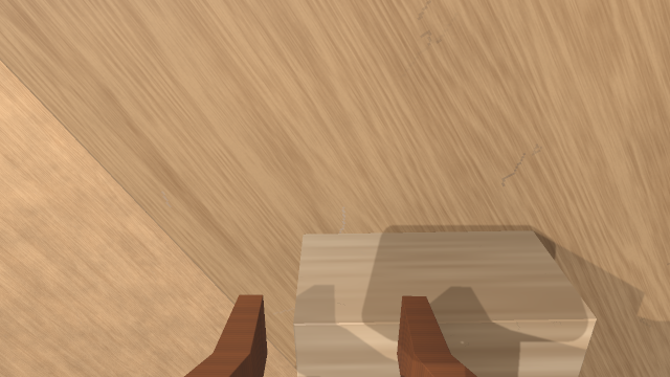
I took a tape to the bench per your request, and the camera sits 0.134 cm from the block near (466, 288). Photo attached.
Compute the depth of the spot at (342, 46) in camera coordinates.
Roughly 0.133 m from the viewpoint.
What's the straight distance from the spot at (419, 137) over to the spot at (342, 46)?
Close to 0.037 m.
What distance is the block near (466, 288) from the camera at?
0.134 cm can't be right. It looks like about 0.134 m.
